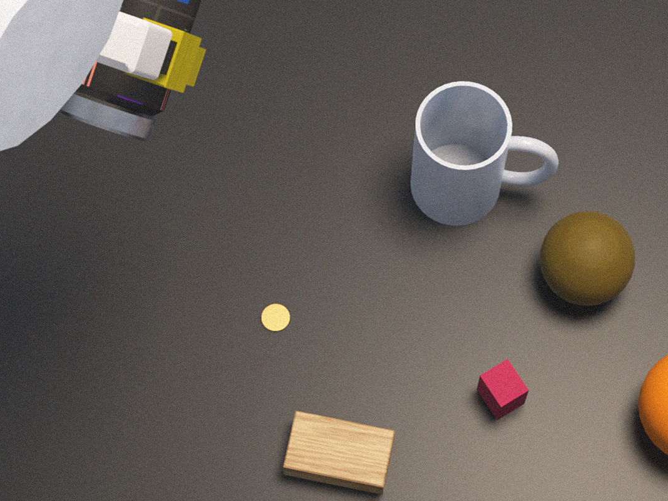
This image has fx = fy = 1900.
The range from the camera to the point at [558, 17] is 4.7 feet.
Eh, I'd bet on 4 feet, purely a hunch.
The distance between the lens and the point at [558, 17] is 4.7 feet.
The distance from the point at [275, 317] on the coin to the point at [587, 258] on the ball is 0.7 feet.
